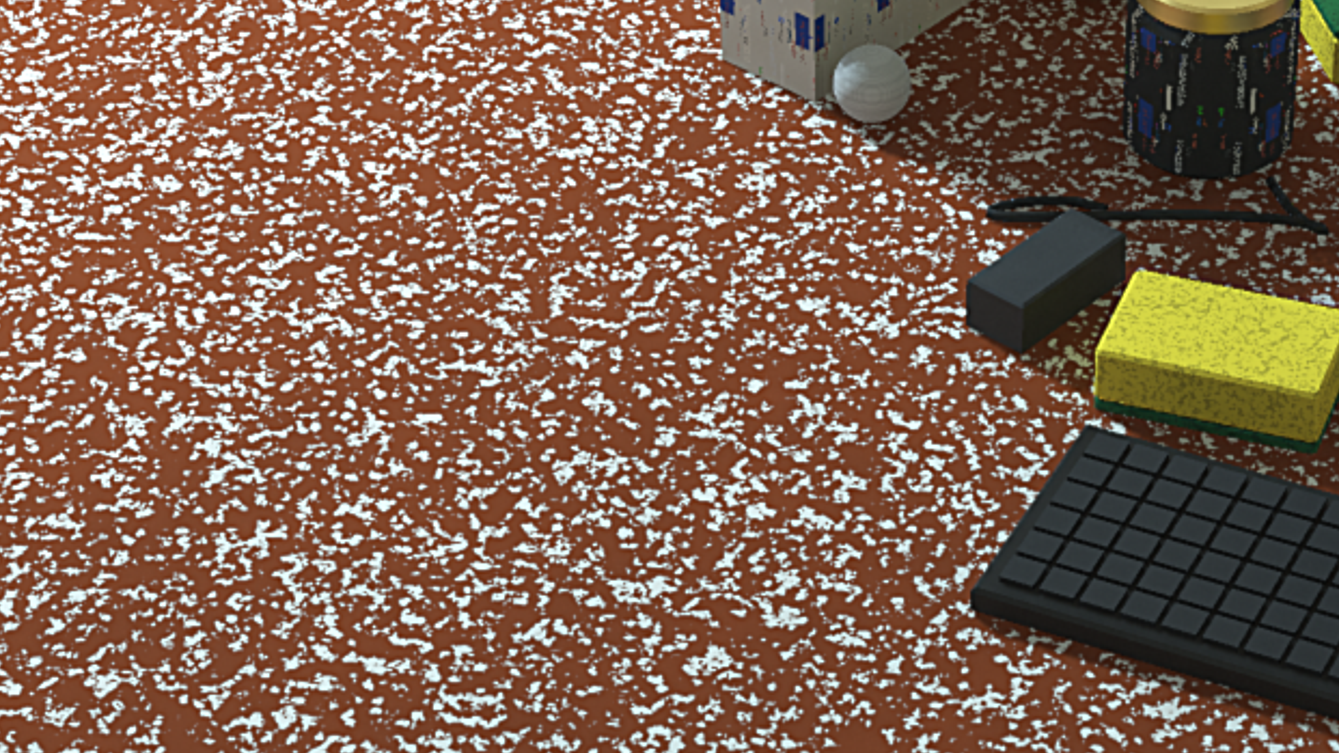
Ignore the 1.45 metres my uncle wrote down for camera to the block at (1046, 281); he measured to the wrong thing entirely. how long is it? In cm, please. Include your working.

Distance: about 199.8 cm
Edge pixels: (978, 328), (1116, 229)
Span in pixels = sqrt((1116 - 978)^2 + (328 - 229)^2) = 170 px
Focal length: about 4190 px
Actual span = distance * span in pixels / focal length = 199.8 * 170 / 4190 = 8.1 cm
